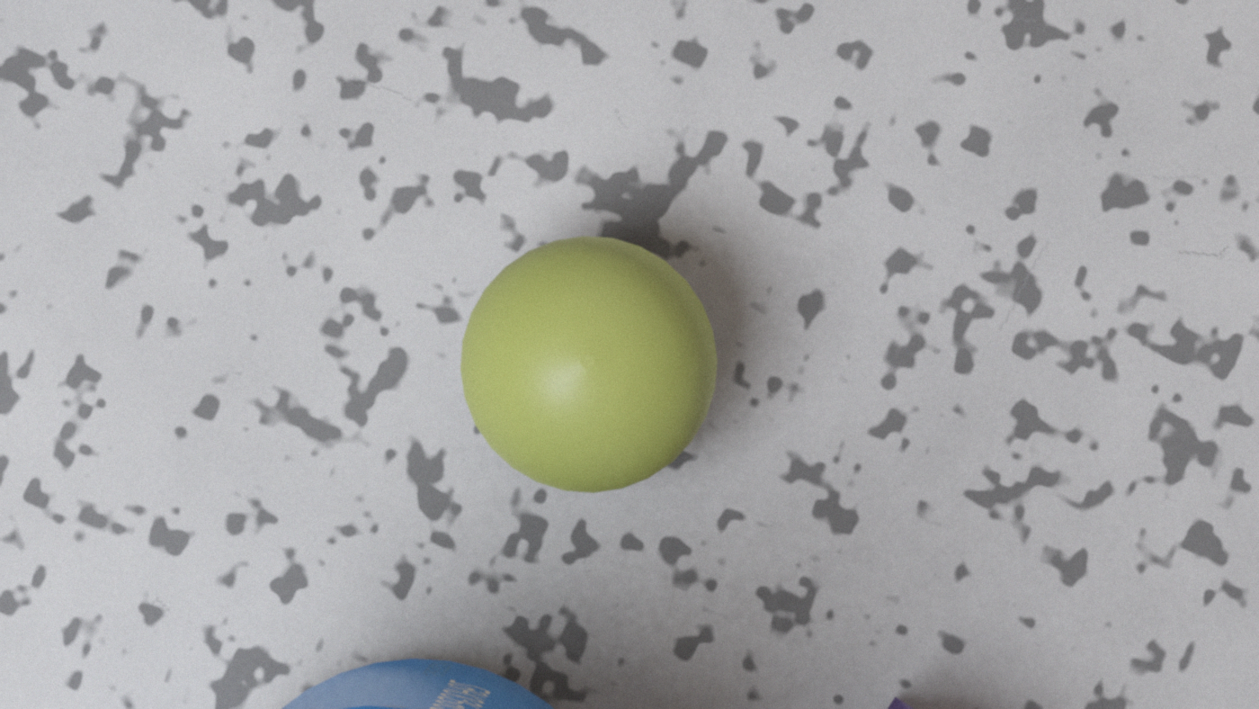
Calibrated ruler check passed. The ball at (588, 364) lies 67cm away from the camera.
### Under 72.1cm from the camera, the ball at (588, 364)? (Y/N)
Y

